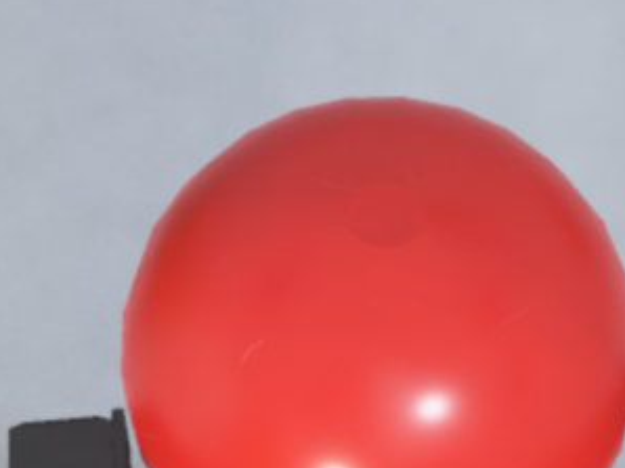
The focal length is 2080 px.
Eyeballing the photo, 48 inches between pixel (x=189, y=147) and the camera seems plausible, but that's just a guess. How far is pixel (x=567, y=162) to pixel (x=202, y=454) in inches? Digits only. 36
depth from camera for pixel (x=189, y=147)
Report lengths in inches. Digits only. 46
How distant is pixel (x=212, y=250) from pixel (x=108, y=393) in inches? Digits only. 35
